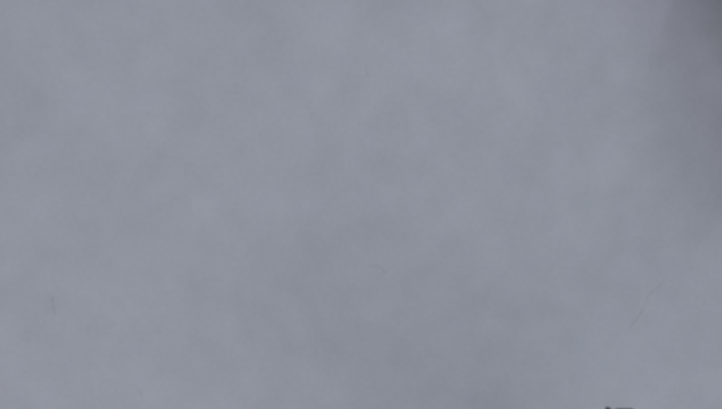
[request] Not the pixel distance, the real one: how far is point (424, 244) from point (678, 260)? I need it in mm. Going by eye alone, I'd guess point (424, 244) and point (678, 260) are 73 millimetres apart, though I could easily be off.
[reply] 58 millimetres
